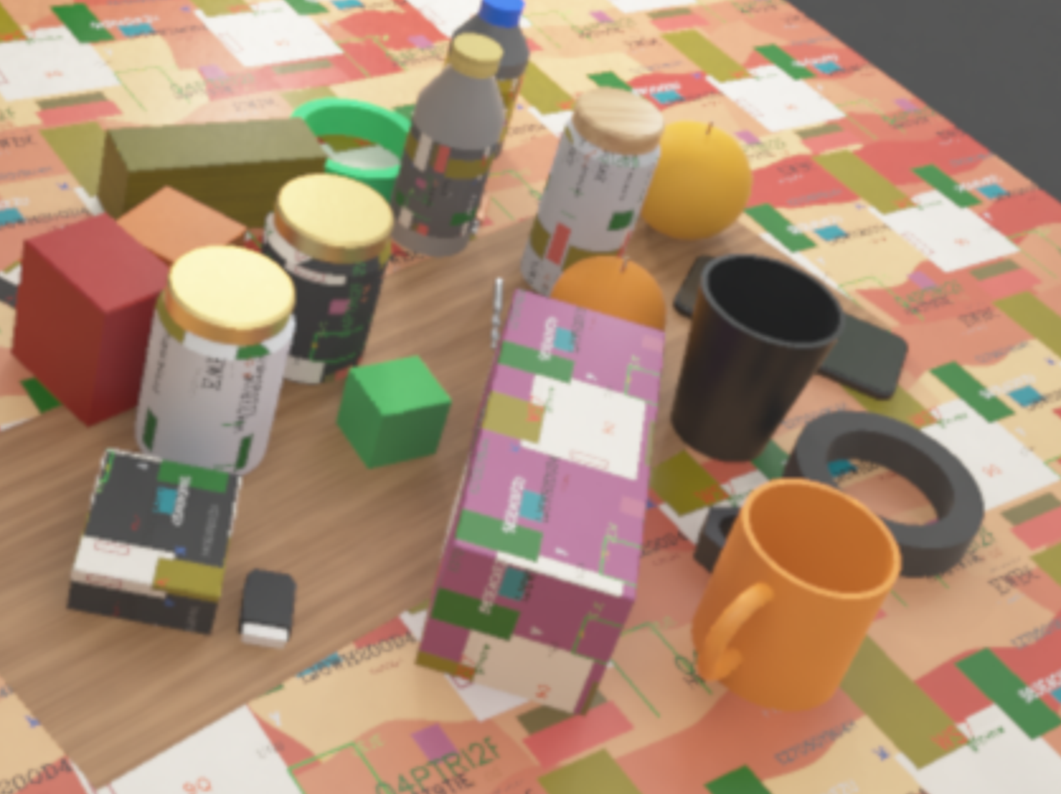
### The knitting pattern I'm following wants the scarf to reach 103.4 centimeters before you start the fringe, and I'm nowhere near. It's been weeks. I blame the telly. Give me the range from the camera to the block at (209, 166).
106.2 centimeters

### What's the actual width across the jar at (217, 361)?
6.7 centimeters

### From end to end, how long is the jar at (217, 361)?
11.3 centimeters

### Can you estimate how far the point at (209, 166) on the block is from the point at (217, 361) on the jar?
22.6 centimeters

